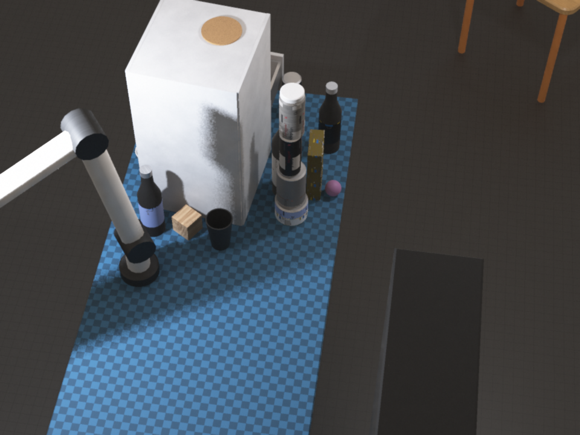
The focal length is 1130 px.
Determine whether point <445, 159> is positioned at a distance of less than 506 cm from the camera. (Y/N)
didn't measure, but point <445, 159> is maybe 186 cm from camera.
Y.

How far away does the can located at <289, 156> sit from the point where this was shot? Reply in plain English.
The can located at <289, 156> is at a depth of 271 cm.

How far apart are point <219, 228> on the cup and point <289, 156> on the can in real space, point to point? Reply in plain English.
The straight-line distance between point <219, 228> on the cup and point <289, 156> on the can is 29 cm.

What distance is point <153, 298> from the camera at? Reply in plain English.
The depth of point <153, 298> is 276 cm.

